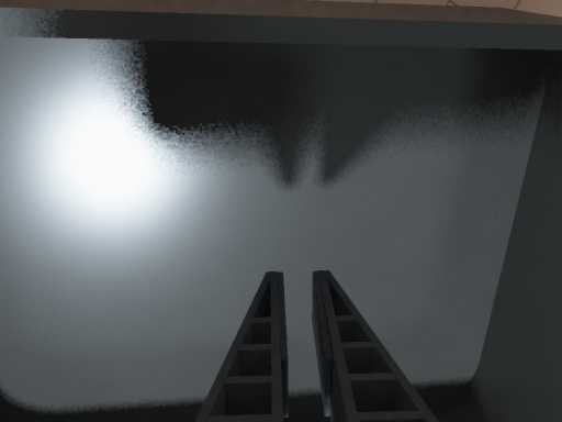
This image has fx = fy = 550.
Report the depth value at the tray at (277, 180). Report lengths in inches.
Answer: 6.3
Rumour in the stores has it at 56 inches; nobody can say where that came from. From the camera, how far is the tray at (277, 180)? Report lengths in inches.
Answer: 6.3
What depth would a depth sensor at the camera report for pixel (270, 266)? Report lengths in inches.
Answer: 6.8
